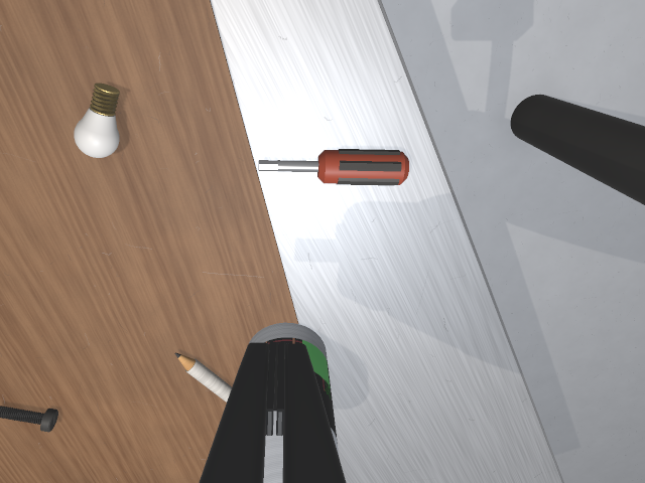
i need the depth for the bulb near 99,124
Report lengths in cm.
20.8

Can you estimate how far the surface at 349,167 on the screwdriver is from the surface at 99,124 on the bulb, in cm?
12.3

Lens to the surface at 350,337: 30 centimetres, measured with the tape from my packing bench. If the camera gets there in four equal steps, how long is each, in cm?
7.5

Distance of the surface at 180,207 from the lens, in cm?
24.8

